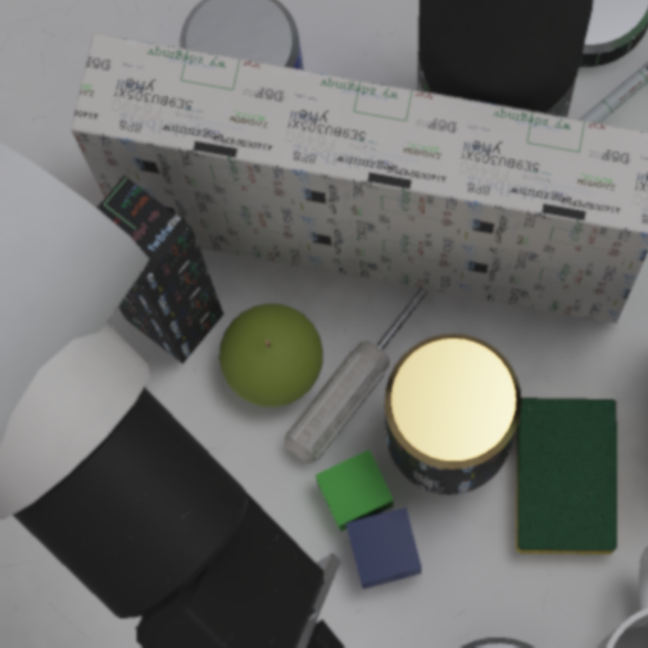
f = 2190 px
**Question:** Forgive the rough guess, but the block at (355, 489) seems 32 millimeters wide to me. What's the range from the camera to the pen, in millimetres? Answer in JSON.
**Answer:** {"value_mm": 1323}

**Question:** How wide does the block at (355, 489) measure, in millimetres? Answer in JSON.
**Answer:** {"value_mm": 35}

